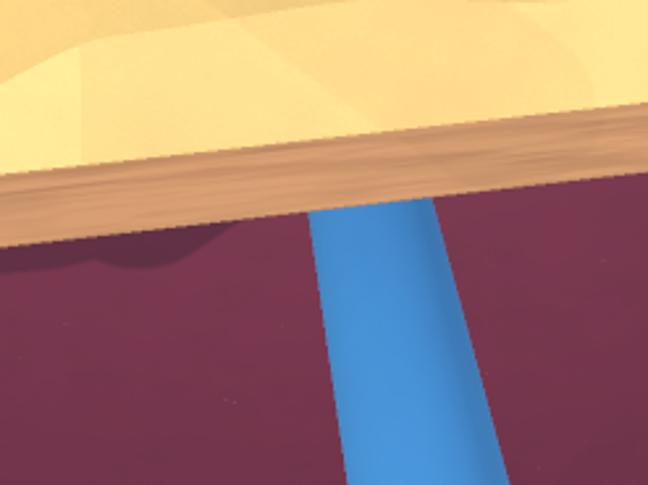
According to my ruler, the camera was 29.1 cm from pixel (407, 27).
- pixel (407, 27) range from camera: 29.1 cm.
